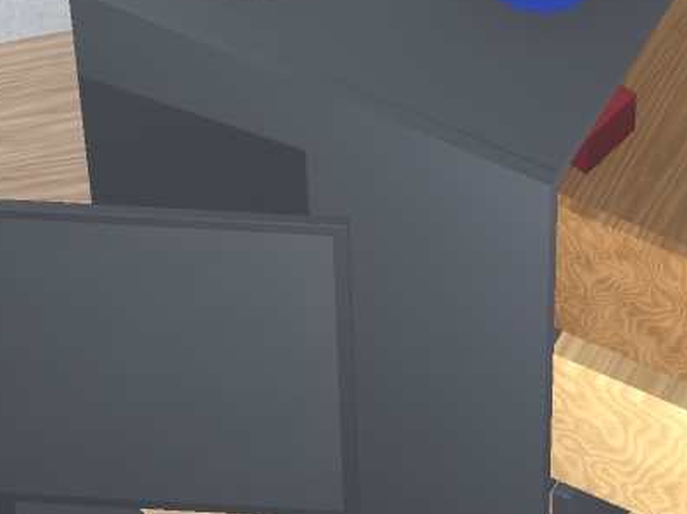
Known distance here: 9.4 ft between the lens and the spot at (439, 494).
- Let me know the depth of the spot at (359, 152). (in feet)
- 8.6 ft
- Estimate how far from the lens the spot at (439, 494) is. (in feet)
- 9.4 ft
